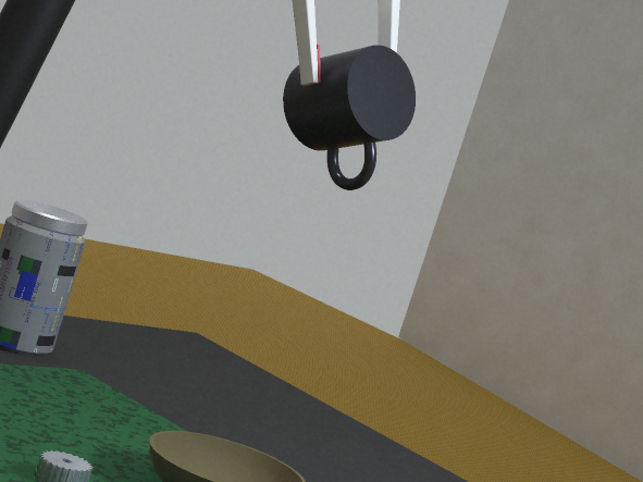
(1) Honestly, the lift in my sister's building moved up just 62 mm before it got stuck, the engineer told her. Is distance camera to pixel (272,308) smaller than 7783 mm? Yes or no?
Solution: yes
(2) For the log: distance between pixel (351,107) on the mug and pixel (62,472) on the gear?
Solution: 362 mm
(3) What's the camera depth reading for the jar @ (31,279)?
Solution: 1321 mm
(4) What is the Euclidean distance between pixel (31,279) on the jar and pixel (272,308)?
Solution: 5097 mm
